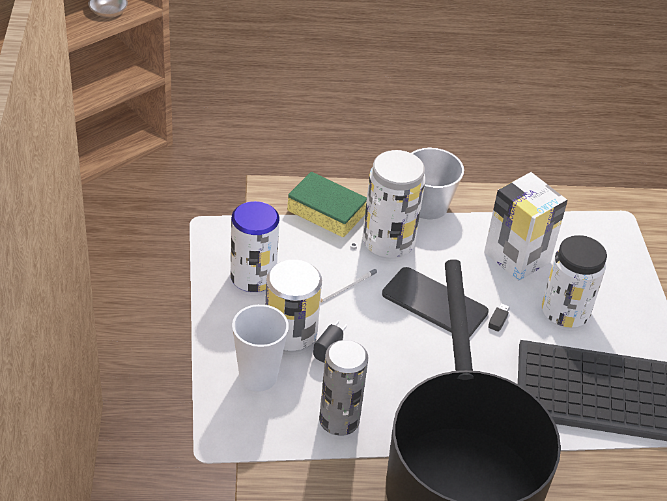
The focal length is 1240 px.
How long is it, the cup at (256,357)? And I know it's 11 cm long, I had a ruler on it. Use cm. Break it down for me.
Actual size ≈ 11.0 cm (your figure)
Answer: 11.0 cm
